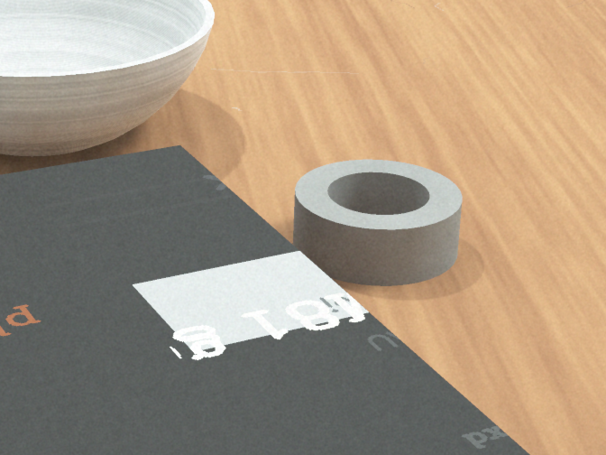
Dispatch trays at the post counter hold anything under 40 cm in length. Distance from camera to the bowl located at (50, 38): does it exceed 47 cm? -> yes
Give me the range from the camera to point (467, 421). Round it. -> 39 cm
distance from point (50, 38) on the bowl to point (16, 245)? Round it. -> 21 cm
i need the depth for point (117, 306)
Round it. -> 44 cm
